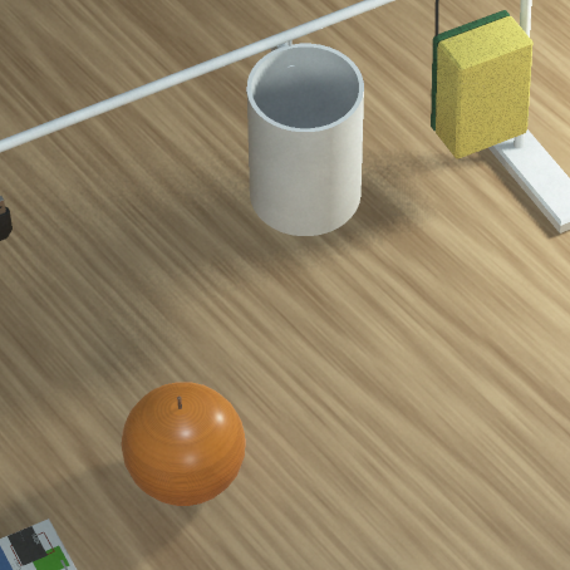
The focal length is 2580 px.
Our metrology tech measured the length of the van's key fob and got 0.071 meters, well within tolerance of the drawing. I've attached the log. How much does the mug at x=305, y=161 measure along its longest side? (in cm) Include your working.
Distance from the camera: about 169.4 cm
Opposite edges: (305, 44), (305, 235)
Span in the image = 235 - 44 = 191 px
Real span = distance from the camera * span in the image / focal length = 169.4 * 191 / 2580 = 12.5 cm
